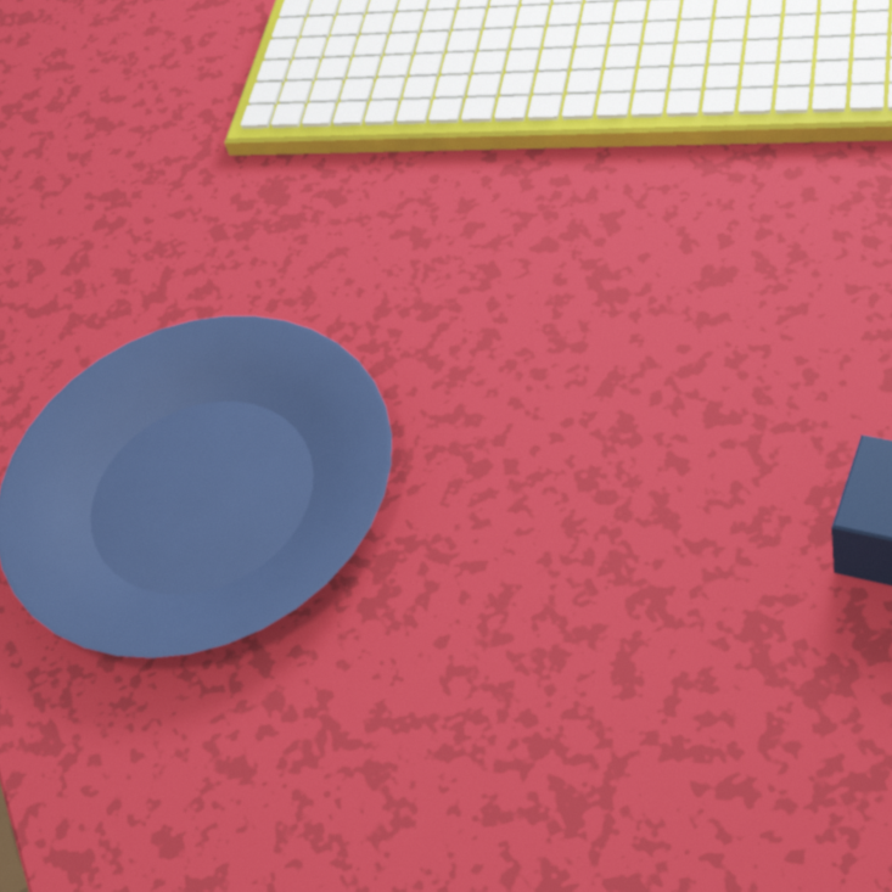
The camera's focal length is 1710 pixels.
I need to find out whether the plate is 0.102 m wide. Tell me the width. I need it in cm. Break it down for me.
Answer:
Depth ≈ 83.6 cm
Opposite edges: (8, 579), (379, 393)
Size in the image = √((379 − 8)² + (579 − 393)²) = 415 px
Real size = depth × size in the image ÷ focal length = 83.6 × 415 ÷ 1710 = 20.3 cm
